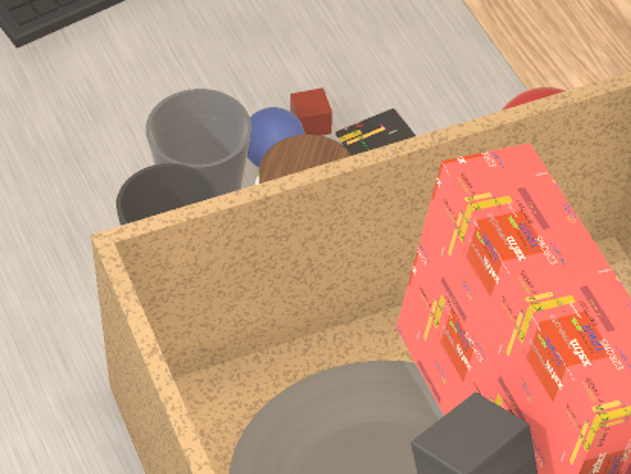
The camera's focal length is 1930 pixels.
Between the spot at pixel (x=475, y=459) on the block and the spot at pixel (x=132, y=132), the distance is 19.5 inches.
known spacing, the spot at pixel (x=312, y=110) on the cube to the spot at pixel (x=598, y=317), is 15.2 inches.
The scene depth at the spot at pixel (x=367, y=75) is 56.1 inches.
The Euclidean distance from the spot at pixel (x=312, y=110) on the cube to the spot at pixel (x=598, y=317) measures 15.2 inches.
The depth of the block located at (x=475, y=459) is 40.6 inches.
